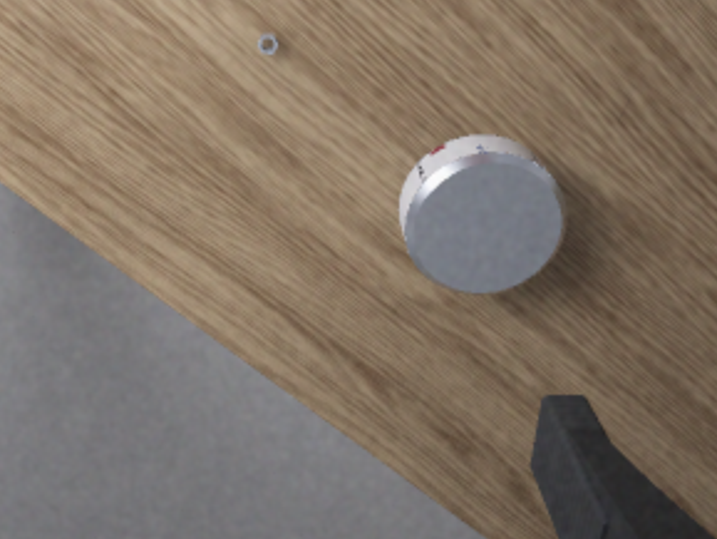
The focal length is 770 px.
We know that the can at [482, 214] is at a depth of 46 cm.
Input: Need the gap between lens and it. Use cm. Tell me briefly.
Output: 46 cm.
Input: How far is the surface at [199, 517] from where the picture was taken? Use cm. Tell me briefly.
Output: It's 165.3 cm away.
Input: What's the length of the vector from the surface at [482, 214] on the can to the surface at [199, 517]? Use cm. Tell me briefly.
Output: I get 137.9 cm.
